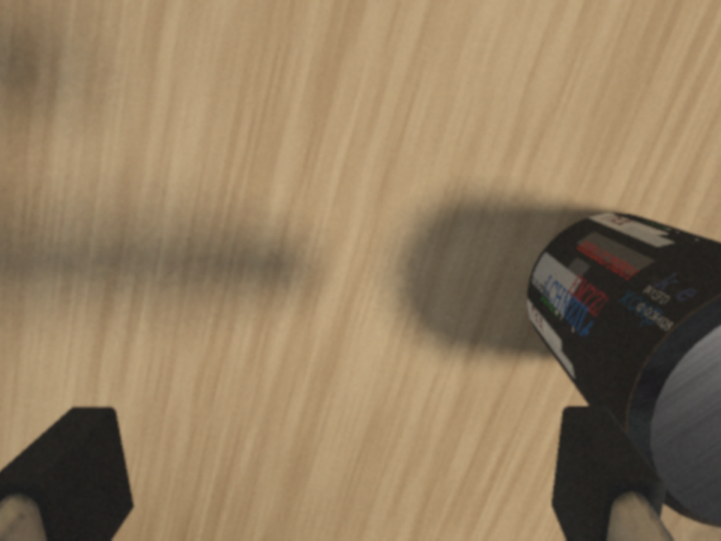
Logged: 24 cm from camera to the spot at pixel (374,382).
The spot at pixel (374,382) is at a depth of 24 cm.
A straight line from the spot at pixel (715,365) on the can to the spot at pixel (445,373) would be 13.6 cm long.
